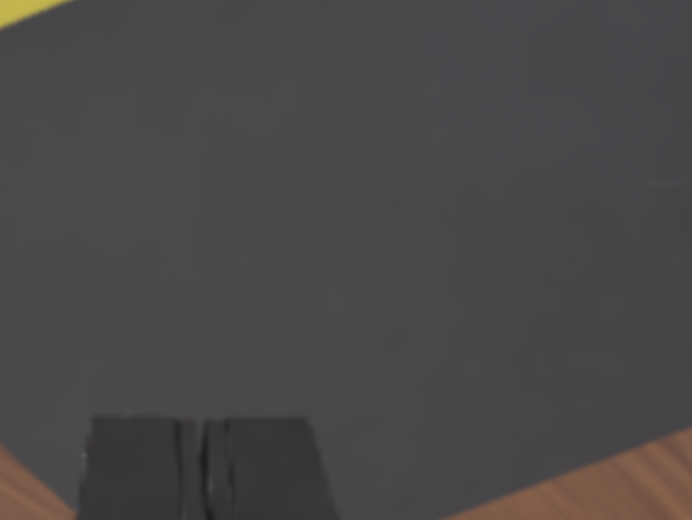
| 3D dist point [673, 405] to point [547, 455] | 1.3 in |
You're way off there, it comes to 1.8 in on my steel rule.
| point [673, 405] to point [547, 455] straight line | 1.8 in |
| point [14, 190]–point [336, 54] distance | 4 in |
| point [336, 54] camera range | 13.1 in |
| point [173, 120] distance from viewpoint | 13.3 in |
